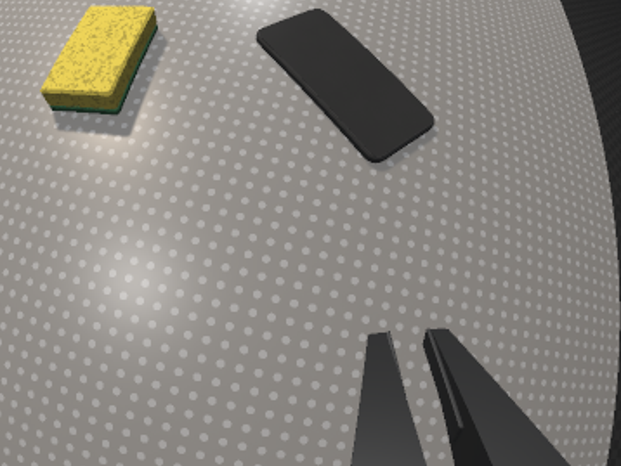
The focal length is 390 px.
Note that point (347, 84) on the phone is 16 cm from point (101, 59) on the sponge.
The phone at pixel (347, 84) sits 24 cm from the camera.
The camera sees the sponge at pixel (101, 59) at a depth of 20 cm.
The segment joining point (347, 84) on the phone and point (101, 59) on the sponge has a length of 16 cm.
